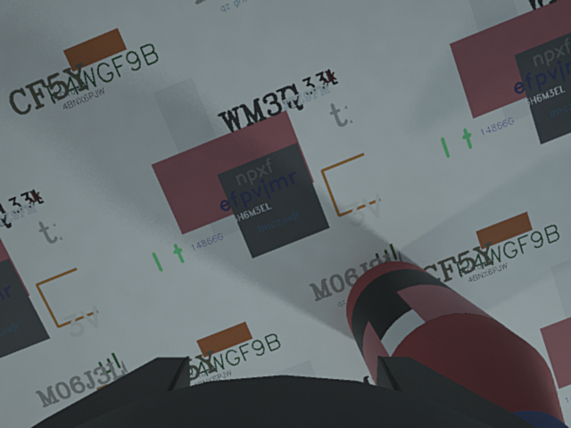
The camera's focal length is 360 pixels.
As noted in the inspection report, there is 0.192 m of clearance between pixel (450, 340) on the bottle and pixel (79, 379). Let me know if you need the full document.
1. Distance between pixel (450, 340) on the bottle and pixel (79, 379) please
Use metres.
0.192 metres
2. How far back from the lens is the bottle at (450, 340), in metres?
approx. 0.113 metres
